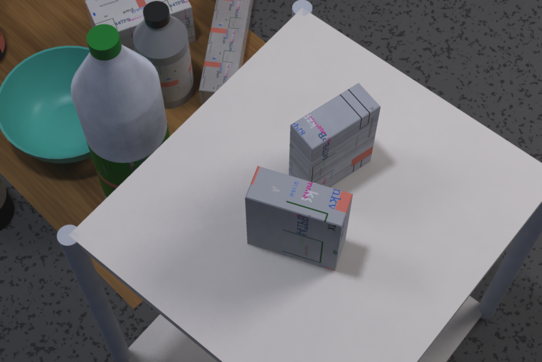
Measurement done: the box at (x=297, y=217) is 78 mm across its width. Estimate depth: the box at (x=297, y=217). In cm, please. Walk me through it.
Physical span: about 7.8 cm, as given
Edges: (245, 203), (346, 233)
Span in pixels = sqrt((346 - 245)^2 + (233 - 203)^2) = 105 px
Focal length: about 940 px
Distance from the camera = focal length * physical span / span in pixels = 940 * 7.8 / 105 = 69.8 cm
